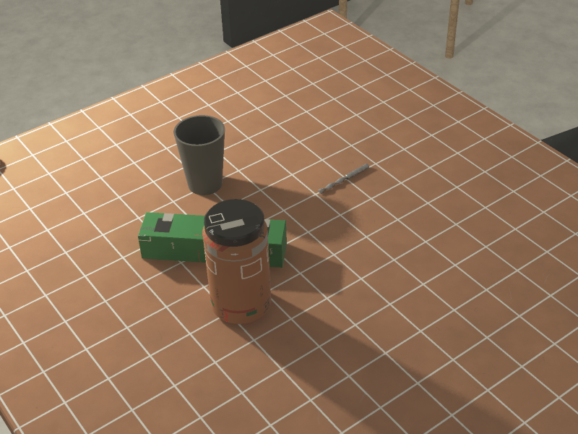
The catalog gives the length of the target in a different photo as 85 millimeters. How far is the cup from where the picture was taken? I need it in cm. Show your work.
Physical size ~ 11.2 cm
Endpoints: (199, 115), (199, 194)
Size in pixels = 194 - 115 = 79 px
Focal length ~ 930 px
Distance = focal length * physical size / size in pixels = 930 * 11.2 / 79 = 131.8 cm
